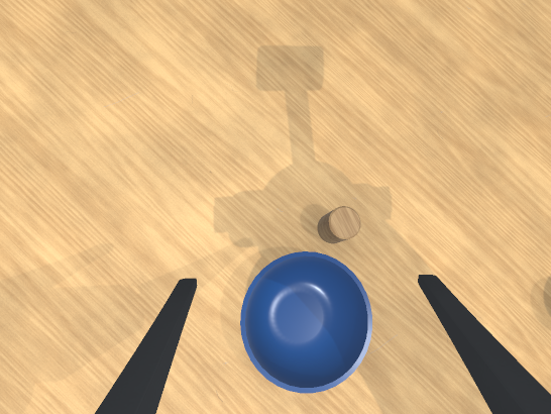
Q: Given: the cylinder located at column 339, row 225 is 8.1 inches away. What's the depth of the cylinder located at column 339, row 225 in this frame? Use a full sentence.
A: Seen from the camera, the cylinder located at column 339, row 225 lies at a depth of 8.1 inches.
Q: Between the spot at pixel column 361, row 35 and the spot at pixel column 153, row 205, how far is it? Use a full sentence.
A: The direct distance between the spot at pixel column 153, row 205 and the spot at pixel column 361, row 35 works out to 6.7 inches.
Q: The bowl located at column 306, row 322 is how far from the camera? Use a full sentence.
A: The range from the camera to the bowl located at column 306, row 322 is 8.5 inches.
